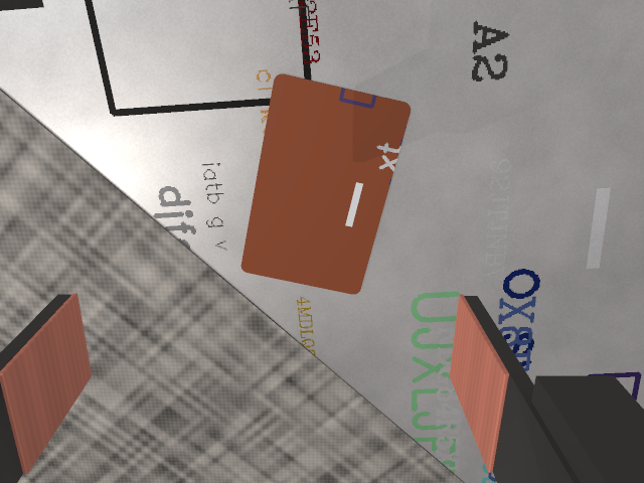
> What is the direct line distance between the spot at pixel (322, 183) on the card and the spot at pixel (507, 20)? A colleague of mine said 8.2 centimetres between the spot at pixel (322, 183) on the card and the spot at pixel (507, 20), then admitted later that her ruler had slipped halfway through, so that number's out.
9.1 centimetres
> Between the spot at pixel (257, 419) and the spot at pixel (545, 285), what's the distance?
15.2 centimetres
